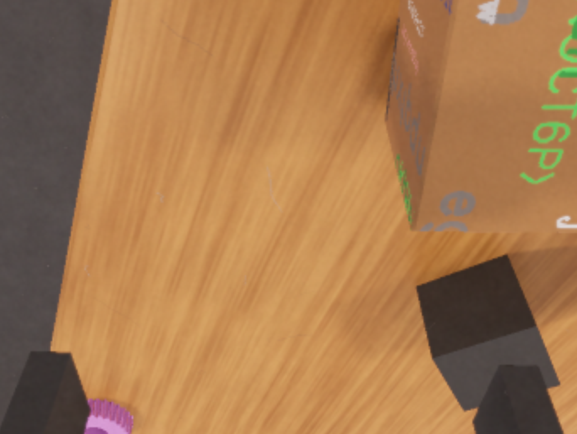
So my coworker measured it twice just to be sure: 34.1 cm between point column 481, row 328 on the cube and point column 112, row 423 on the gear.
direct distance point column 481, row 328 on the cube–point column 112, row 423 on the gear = 34.1 cm
